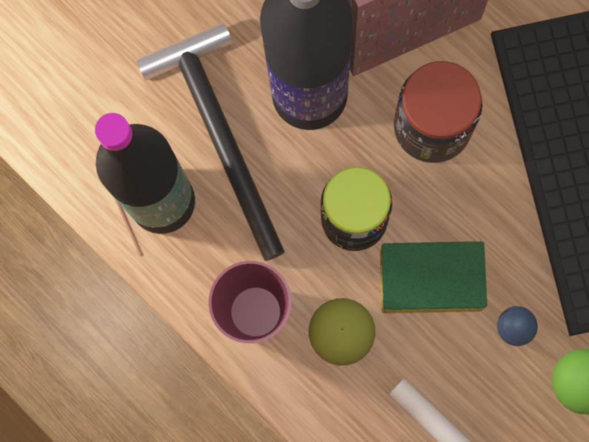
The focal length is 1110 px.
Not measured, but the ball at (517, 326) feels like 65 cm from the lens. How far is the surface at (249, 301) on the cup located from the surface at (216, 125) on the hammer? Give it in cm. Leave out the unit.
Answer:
20.3
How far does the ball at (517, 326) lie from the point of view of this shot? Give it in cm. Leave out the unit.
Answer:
118
